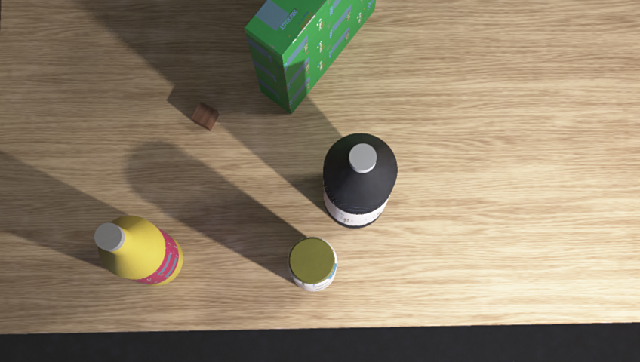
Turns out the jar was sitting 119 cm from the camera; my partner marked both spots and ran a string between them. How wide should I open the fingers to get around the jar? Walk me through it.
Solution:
Depth = 119.0 cm, as given
Opposite edges: (287, 263), (336, 263)
Size in pixels = 336 - 287 = 49 px
Focal length ≈ 960 px
Physical size = depth · size in pixels / focal length = 119.0 · 49 / 960 = 6.1 cm
